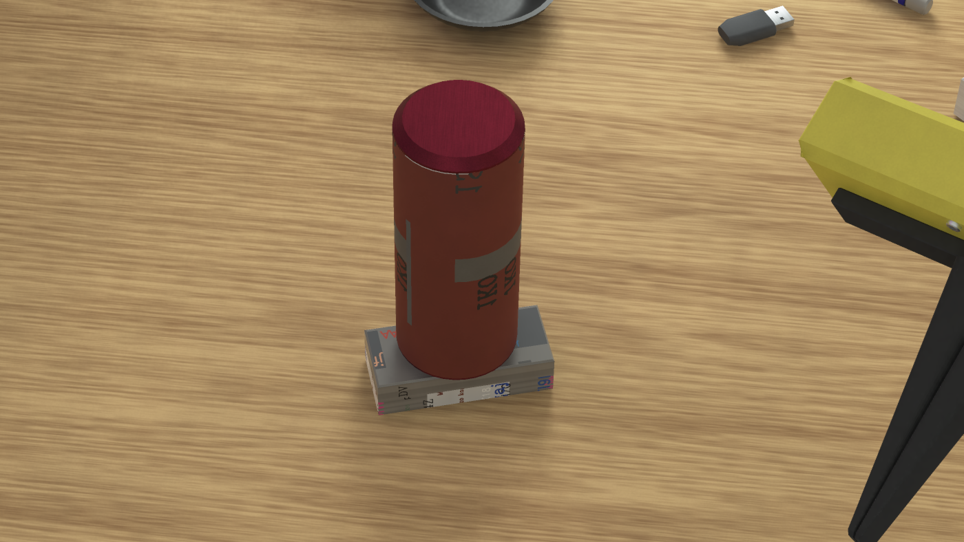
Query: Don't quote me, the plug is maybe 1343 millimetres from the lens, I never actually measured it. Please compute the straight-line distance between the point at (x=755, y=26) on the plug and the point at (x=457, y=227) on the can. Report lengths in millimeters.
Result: 314 millimetres or so.
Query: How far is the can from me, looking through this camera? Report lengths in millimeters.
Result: 928 millimetres.
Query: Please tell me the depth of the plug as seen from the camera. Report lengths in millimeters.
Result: 1183 millimetres, roughly.
